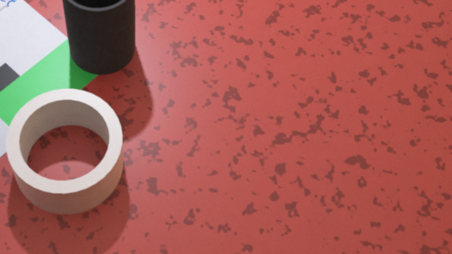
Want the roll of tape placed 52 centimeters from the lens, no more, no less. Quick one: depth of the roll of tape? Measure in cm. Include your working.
Physical size ≈ 9.5 cm
Endpoints: (12, 169), (121, 133)
Apparent size = √((121 − 12)² + (169 − 133)²) = 115 px
Focal length ≈ 680 px
Depth = focal length × physical size ÷ apparent size = 680 × 9.5 ÷ 115 = 56.2 cm
